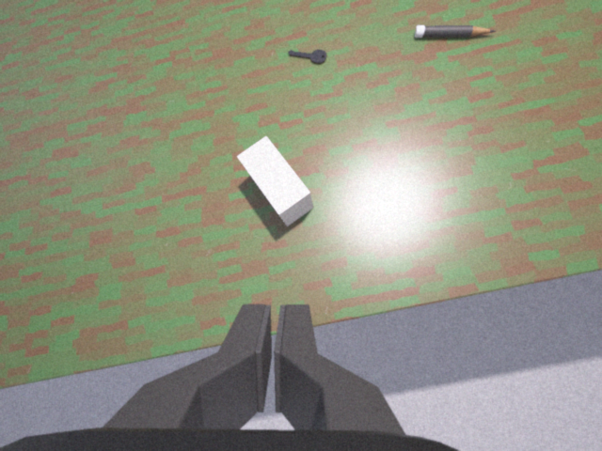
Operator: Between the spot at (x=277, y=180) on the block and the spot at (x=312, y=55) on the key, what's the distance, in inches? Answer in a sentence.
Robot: The vector from the spot at (x=277, y=180) on the block to the spot at (x=312, y=55) on the key has a length of 7.8 in.
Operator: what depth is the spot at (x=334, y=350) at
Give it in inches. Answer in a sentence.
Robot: The spot at (x=334, y=350) has a depth from the camera of 38.3 in.
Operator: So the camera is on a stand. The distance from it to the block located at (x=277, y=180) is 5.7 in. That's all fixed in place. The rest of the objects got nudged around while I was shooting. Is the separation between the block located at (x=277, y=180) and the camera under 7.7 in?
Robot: Yep
